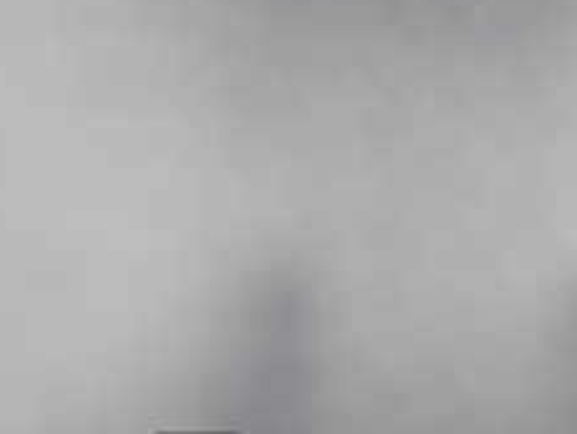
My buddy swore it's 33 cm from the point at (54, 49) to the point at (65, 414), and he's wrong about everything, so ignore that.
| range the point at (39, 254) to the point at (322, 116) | 5 cm. |
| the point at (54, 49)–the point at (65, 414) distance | 5.8 cm. |
